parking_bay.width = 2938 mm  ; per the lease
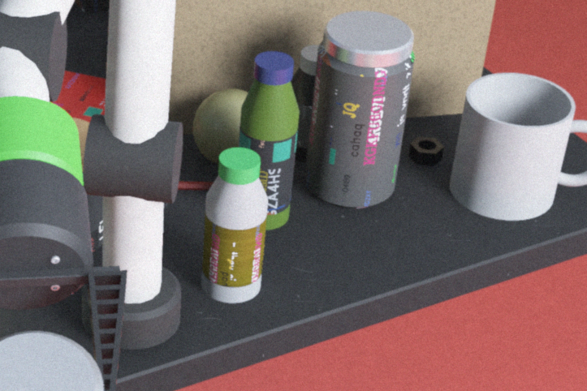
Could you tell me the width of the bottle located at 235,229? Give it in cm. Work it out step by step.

Distance ≈ 106.7 cm
Edges: (205, 223), (265, 227)
Size in pixels = sqrt((265 - 205)^2 + (227 - 223)^2) = 60 px
Focal length ≈ 1430 px
Physical size = distance * size in pixels / focal length = 106.7 * 60 / 1430 = 4.5 cm
